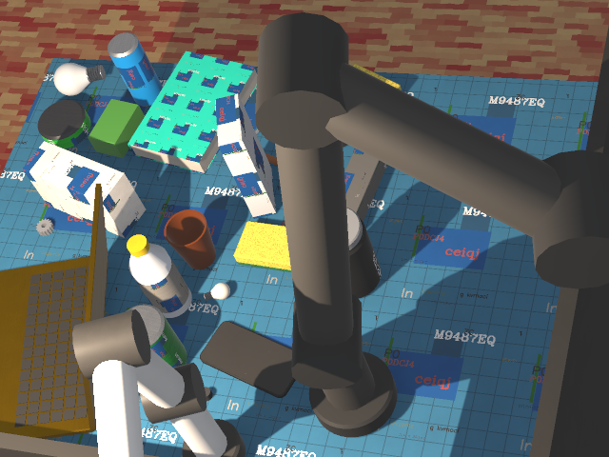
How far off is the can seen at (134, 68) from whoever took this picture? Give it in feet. 7.2
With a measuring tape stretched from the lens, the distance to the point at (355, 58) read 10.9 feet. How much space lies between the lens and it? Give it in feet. 10.9
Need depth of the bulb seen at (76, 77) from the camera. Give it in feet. 7.4
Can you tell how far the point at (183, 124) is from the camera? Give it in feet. 7.1
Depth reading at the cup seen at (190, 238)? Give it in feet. 6.7
